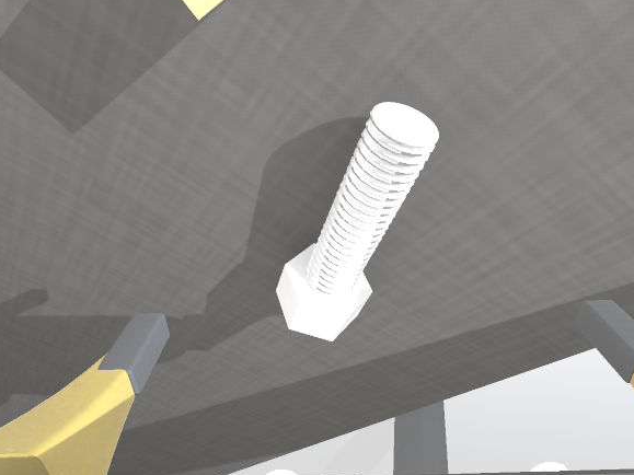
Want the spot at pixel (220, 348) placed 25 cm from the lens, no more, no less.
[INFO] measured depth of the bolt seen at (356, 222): 12.2 cm
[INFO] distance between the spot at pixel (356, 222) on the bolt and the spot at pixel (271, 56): 5.5 cm
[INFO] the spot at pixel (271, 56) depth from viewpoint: 11.5 cm
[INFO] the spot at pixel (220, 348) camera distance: 24.2 cm
